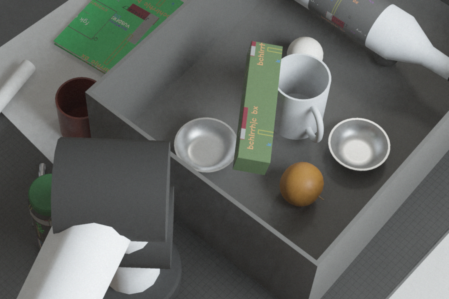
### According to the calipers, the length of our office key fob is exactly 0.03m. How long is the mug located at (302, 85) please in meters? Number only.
0.13

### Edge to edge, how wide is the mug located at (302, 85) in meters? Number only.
0.07

